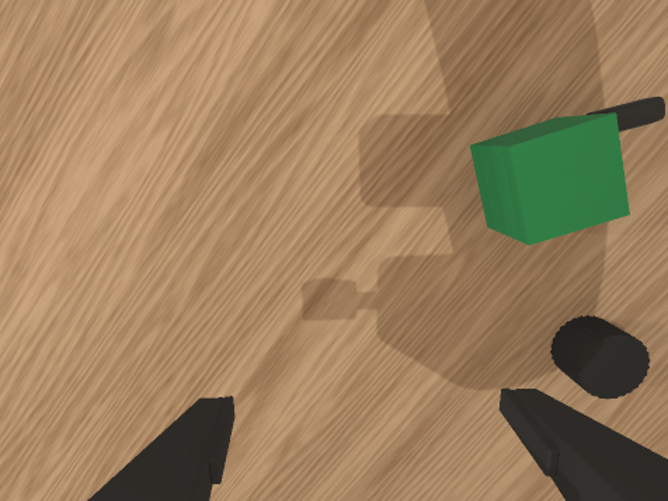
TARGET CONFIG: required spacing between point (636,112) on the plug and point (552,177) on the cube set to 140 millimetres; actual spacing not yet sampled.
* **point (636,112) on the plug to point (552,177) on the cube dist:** 80 millimetres.
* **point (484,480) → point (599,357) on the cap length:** 121 millimetres.
